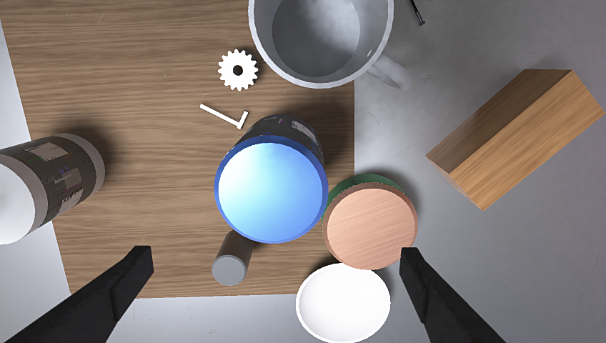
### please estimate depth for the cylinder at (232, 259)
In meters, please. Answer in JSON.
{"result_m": 0.307}

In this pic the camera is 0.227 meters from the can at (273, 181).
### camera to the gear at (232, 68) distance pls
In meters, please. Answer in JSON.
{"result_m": 0.295}

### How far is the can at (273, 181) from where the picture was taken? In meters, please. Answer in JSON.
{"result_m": 0.227}

